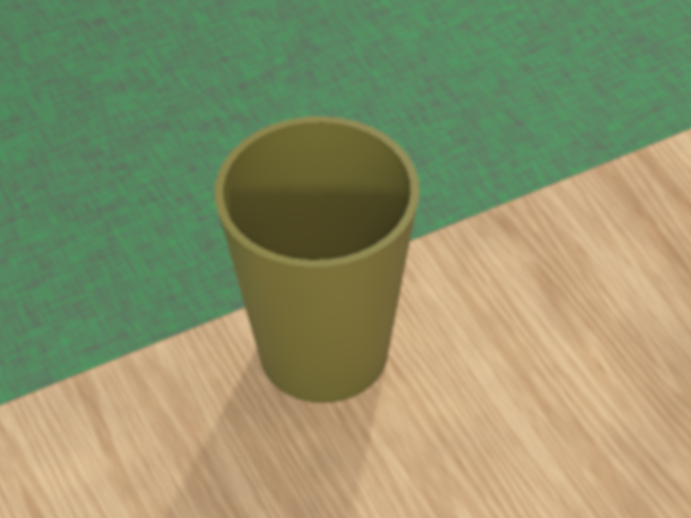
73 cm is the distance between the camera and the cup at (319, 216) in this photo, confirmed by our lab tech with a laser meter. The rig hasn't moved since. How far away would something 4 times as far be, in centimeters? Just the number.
292
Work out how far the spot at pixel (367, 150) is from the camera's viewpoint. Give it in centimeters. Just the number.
70.1
